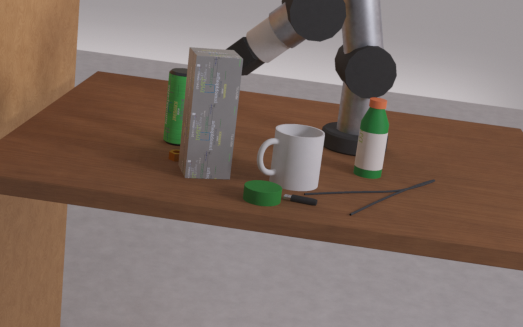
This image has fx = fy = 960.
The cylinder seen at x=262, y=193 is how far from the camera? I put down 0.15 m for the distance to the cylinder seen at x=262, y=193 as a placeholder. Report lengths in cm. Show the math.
True span ≈ 5.9 cm
Endpoints: (243, 190), (281, 195)
Span in pixels = √((281 - 243)² + (195 - 190)²) = 38 px
Depth = focal length · true span / span in pixels = 960 · 5.9 / 38 = 149.1 cm
